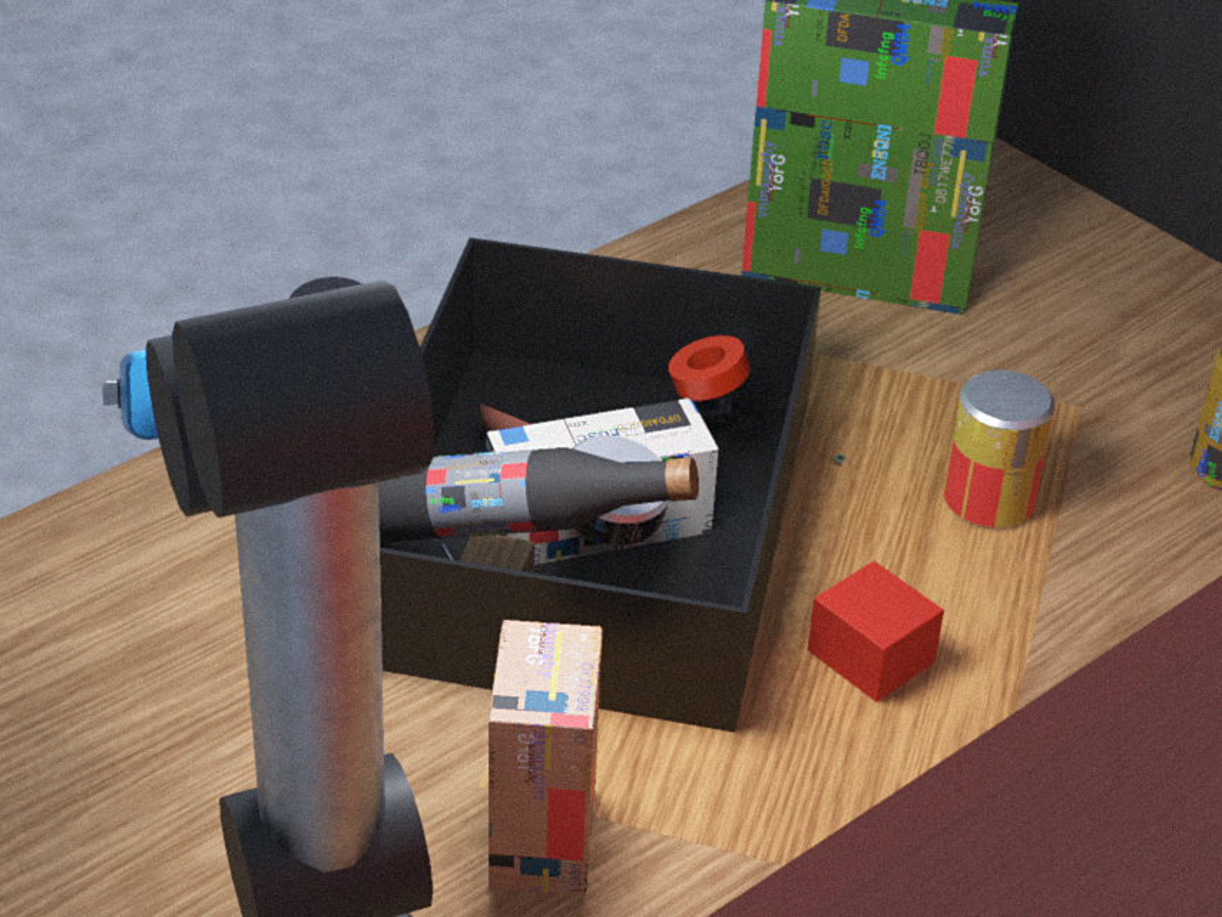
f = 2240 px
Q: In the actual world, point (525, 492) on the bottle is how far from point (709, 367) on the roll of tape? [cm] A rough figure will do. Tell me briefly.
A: roughly 25 cm
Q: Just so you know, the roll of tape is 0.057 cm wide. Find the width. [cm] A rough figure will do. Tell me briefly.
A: That 0.057 cm doesn't fit this picture. I'd estimate 6 cm.
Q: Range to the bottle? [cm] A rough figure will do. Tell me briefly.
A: Looks like 159 cm.
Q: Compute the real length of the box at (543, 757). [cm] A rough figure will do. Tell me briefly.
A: 18 cm or so.
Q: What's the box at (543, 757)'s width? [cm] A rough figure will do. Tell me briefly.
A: I'd estimate 7 cm.
